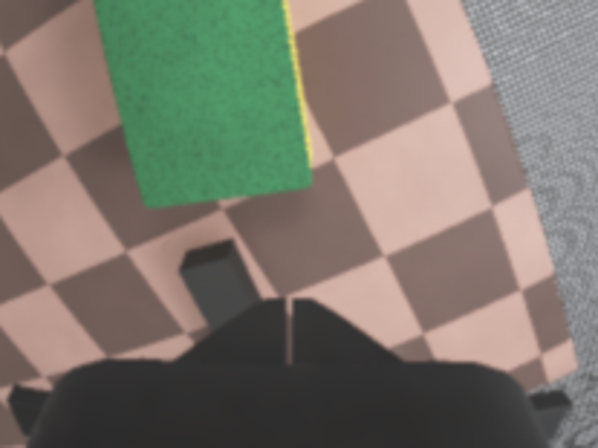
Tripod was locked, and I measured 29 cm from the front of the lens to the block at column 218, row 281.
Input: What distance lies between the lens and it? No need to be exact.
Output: The camera is 29 cm from the block at column 218, row 281.
